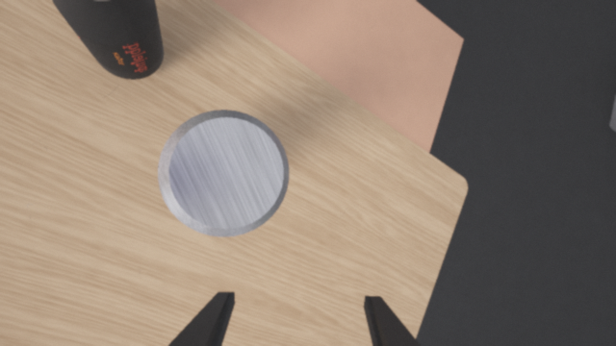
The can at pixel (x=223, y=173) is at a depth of 5 inches.
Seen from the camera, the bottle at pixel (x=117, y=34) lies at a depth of 6 inches.
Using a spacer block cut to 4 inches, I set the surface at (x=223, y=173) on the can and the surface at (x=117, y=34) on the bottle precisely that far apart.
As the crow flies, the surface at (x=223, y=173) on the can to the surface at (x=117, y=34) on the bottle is 4 inches.
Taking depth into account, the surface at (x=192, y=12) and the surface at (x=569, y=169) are 73 inches apart.
